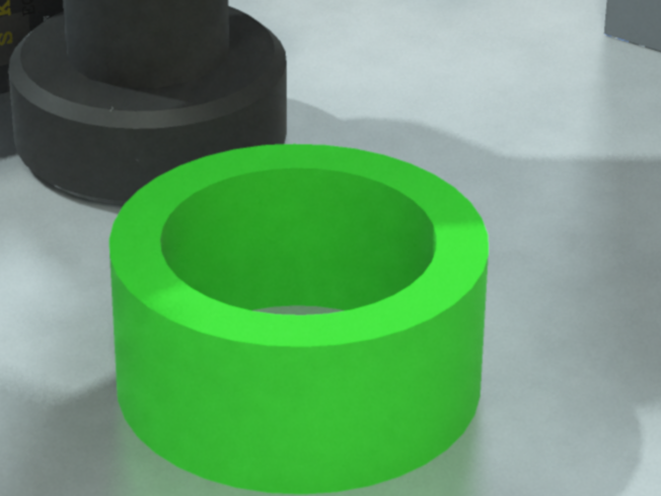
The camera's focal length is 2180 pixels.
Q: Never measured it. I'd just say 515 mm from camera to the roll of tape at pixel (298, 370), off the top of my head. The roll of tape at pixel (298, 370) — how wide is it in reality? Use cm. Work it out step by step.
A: Depth ~ 58.9 cm
Edges: (113, 319), (484, 319)
Size in pixels = 484 - 113 = 371 px
Real size = depth * size in pixels / focal length = 58.9 * 371 / 2180 = 10.0 cm
